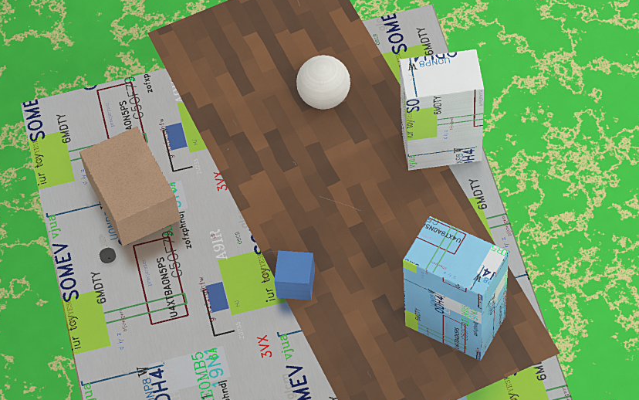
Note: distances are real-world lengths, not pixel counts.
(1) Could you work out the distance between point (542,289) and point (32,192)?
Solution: 2.9 feet.
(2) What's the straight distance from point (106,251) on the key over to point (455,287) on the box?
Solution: 1.5 feet.
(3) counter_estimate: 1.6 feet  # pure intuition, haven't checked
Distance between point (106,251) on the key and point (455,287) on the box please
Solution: 1.5 feet.
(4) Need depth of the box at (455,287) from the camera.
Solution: 7 feet.
